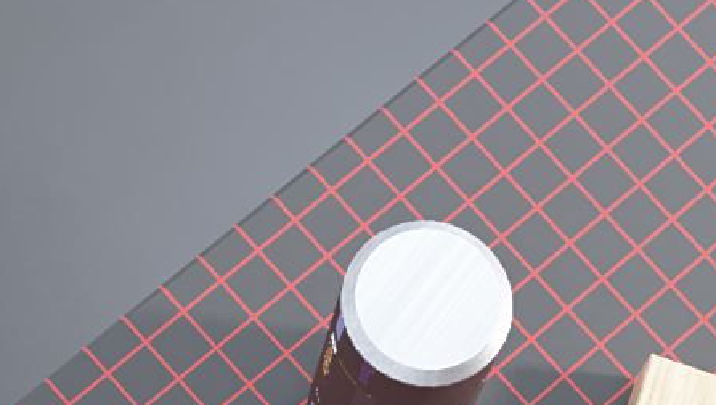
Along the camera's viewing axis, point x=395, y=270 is 1078 mm out.
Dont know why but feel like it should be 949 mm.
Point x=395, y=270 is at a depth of 1078 mm.
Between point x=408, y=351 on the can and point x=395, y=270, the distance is 26 mm.
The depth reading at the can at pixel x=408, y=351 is 1070 mm.
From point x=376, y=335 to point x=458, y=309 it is 27 mm.
